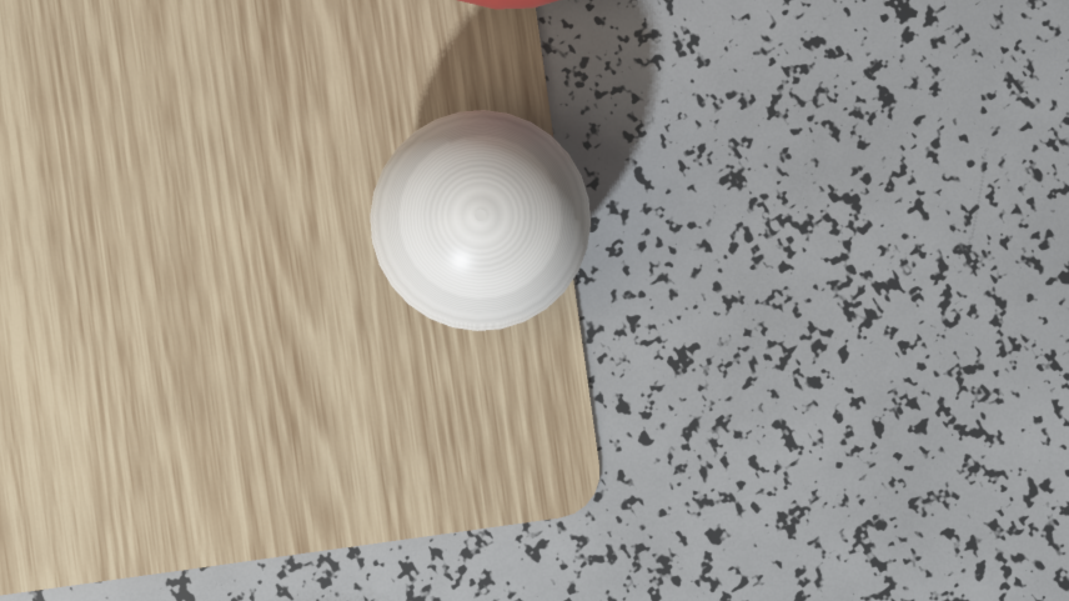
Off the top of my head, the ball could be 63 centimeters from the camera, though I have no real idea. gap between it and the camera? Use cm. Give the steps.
Actual span ~ 5.6 cm
Edges: (402, 143), (558, 298)
Apparent span = sqrt((558 - 402)**2 + (298 - 143)**2) = 220 px
Focal length ~ 2830 px
Depth = focal length * actual span / apparent span = 2830 * 5.6 / 220 = 72.0 cm
